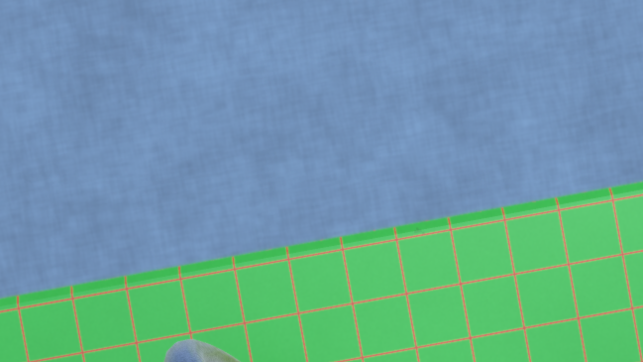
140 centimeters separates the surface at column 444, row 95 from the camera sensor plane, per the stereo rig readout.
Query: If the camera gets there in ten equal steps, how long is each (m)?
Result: 0.14
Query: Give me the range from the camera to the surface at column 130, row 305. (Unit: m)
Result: 0.498
